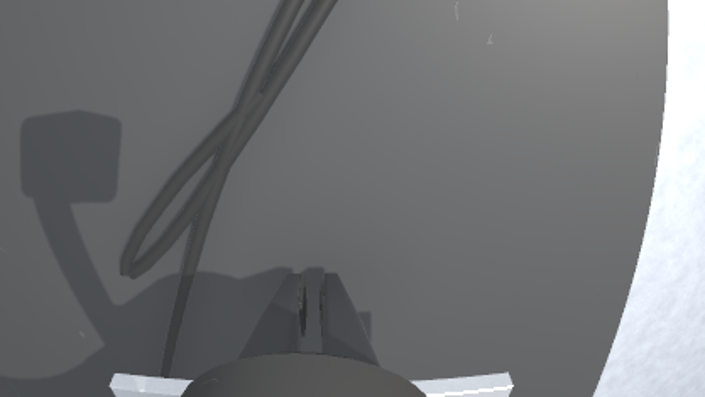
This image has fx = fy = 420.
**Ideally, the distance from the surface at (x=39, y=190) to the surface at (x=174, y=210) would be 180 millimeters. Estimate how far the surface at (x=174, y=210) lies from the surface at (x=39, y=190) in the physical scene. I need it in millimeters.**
70 millimeters

